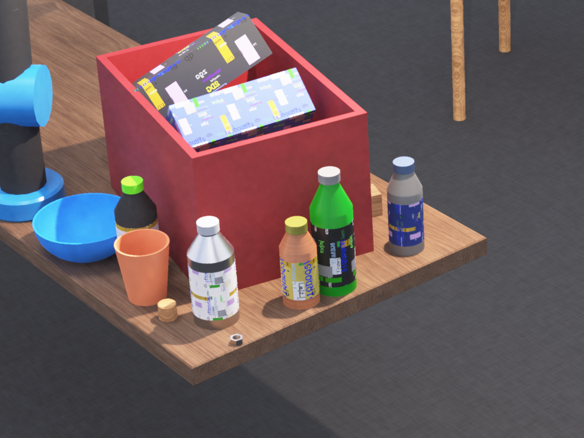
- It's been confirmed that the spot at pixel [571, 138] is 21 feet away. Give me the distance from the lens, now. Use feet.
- 21 feet
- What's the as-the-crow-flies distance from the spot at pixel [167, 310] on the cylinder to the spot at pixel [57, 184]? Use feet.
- 1.8 feet
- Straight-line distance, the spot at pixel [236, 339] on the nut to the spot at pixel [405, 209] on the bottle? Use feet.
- 1.5 feet
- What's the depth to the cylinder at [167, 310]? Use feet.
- 12.8 feet
